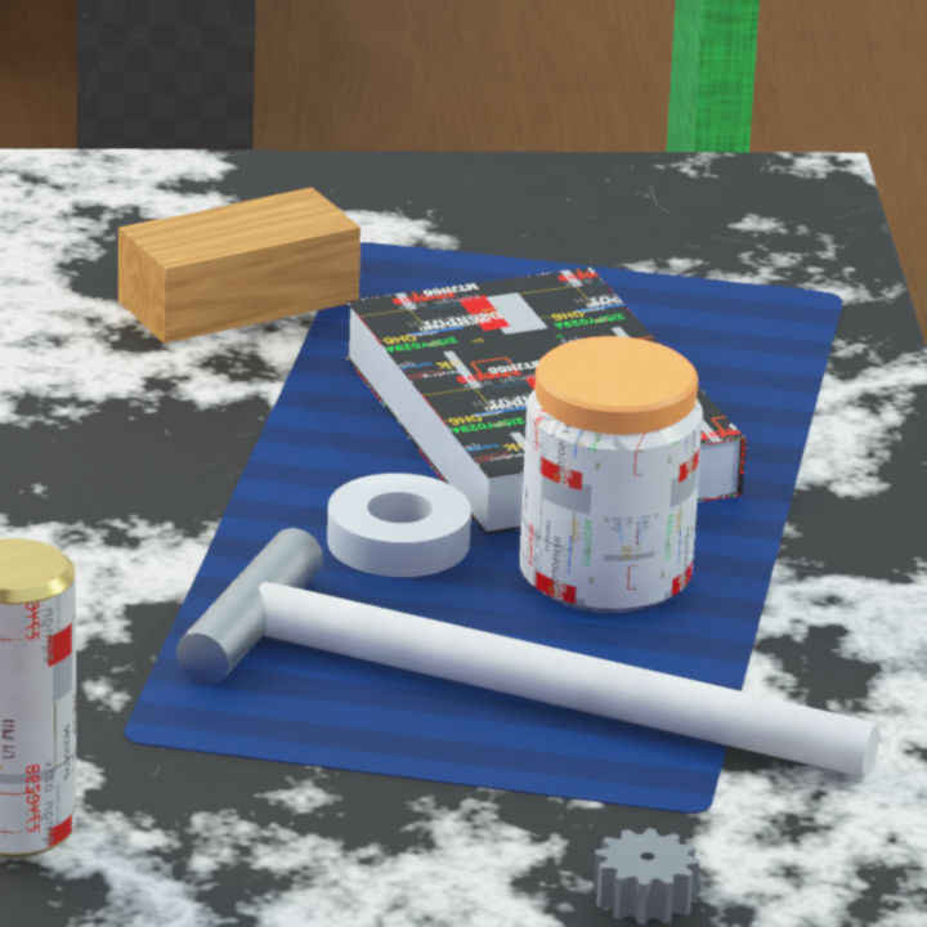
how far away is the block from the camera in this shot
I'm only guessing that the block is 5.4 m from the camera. 2.69 m.
